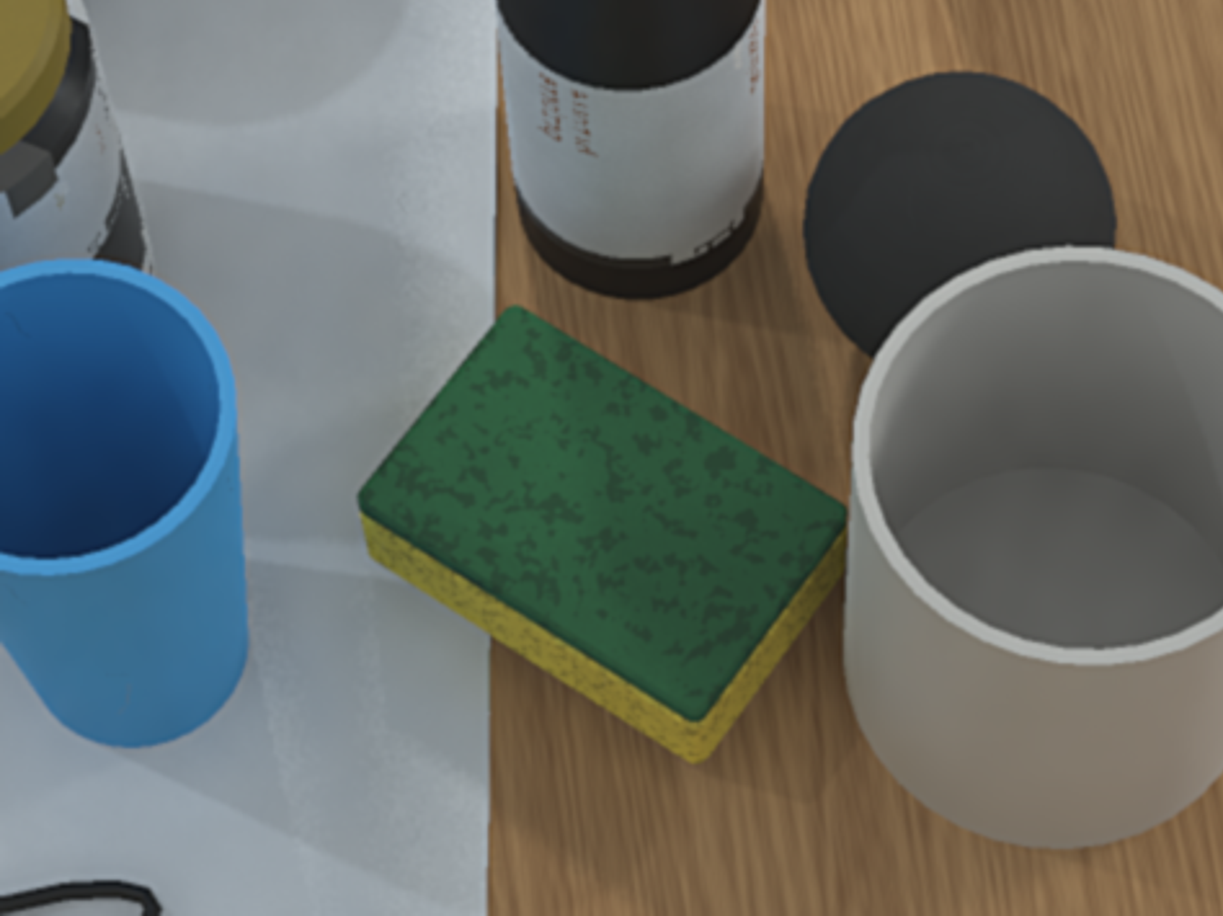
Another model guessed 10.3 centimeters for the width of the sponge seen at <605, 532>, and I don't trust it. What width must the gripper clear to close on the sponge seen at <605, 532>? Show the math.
Depth ~ 83.4 cm
Edges: (522, 655), (681, 405)
Apparent size = sqrt((681 - 522)**2 + (655 - 405)**2) = 296 px
Focal length ~ 4030 px
Physical size = depth * apparent size / focal length = 83.4 * 296 / 4030 = 6.1 cm
